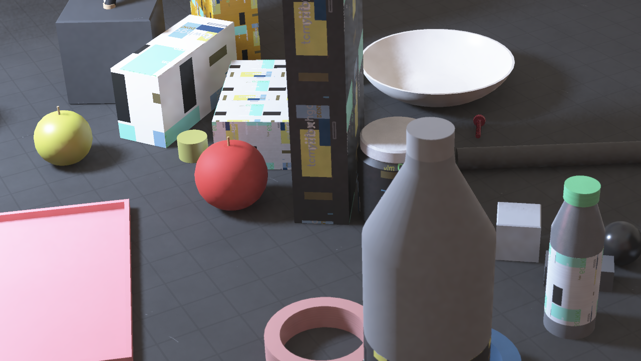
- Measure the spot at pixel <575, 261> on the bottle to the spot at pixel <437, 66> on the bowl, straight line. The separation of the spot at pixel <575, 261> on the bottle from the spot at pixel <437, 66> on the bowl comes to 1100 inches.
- About 22.4 inches, going by the photo. Is 1100 inches a typo?
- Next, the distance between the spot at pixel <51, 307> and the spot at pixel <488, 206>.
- approximately 18.1 inches
